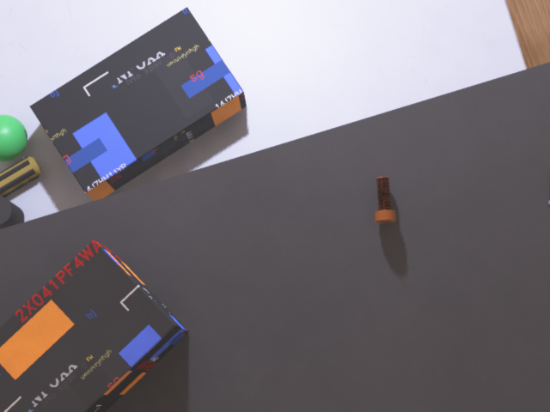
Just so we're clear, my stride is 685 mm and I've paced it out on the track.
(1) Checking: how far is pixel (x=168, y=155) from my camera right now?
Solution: 1177 mm.
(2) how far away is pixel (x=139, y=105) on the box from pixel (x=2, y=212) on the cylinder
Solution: 152 mm.
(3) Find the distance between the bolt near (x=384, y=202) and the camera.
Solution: 759 mm.
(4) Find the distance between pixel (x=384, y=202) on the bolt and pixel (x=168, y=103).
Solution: 409 mm.
